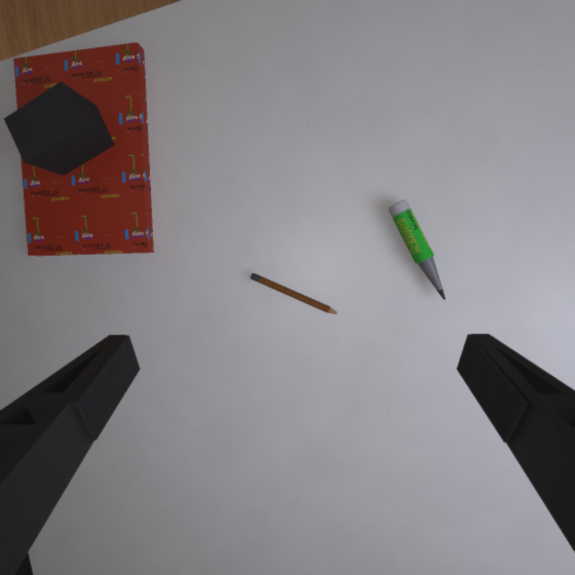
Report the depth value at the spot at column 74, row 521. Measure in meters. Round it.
0.4

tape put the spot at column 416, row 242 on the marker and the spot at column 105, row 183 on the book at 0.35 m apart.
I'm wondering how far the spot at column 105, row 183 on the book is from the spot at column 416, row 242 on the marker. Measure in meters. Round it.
0.35

